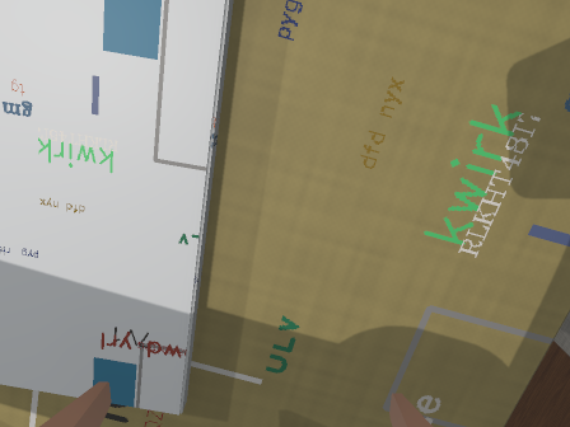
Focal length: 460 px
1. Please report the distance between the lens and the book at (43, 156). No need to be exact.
15 cm
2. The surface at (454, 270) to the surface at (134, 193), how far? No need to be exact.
12 cm
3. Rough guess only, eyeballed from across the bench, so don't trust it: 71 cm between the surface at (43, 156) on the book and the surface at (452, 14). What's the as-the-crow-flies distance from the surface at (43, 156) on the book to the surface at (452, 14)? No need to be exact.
14 cm
